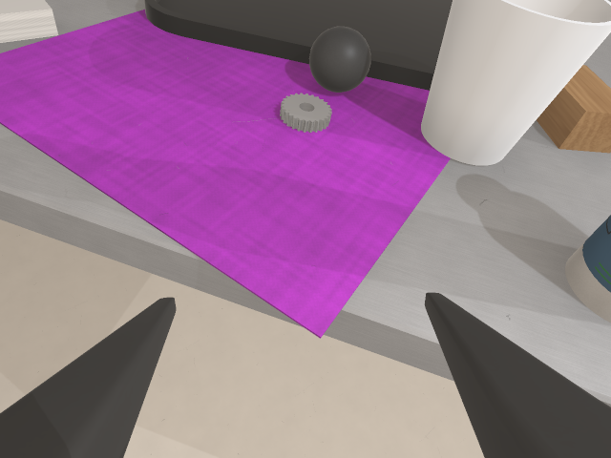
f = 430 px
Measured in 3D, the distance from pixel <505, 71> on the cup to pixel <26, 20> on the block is 30.2 centimeters.
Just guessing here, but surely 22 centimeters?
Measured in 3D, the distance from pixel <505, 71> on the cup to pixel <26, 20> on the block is 30.2 centimeters.
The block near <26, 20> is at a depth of 28.9 centimeters.
